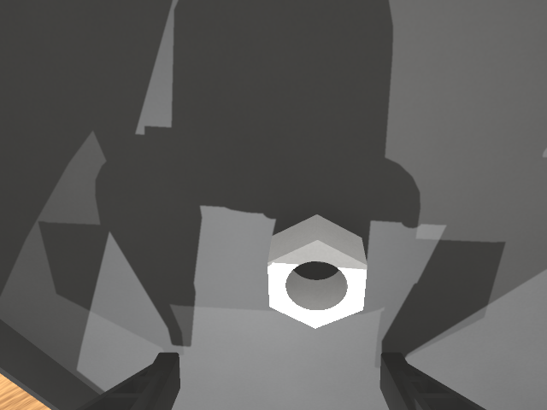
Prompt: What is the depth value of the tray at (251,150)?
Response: ~11 centimetres

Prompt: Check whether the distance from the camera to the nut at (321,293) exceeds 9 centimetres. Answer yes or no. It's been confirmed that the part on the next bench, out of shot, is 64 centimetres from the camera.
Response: Yes

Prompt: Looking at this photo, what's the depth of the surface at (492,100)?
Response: ~10 centimetres

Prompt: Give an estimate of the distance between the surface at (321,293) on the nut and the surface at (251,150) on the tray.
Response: ~5 centimetres

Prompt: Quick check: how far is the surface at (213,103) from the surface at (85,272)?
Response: ~7 centimetres

